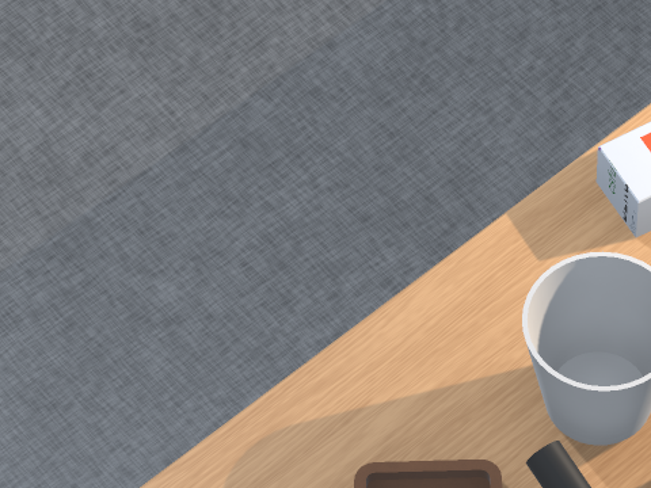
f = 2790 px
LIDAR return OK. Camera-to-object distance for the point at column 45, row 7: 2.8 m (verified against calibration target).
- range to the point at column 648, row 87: 2.71 m
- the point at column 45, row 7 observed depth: 2.8 m
